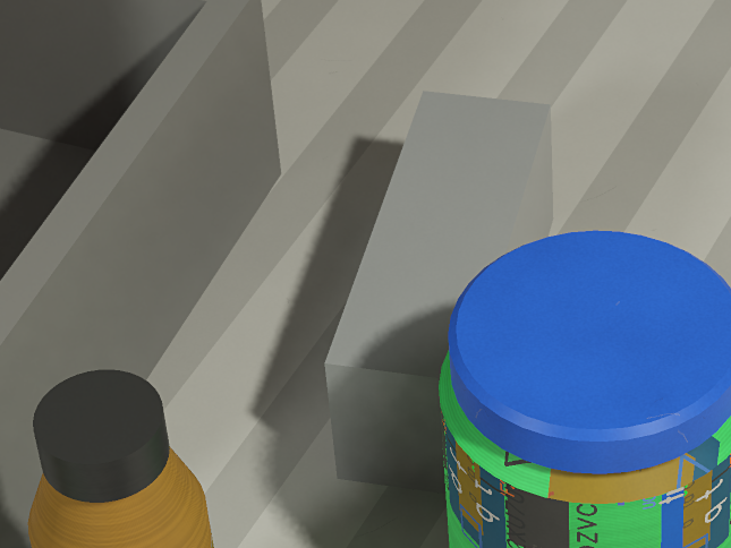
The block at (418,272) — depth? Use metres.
About 0.722 m
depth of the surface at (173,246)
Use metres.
About 0.76 m
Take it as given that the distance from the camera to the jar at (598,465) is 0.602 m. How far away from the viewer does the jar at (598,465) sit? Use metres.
0.602 m
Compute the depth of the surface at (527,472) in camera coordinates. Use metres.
About 0.611 m
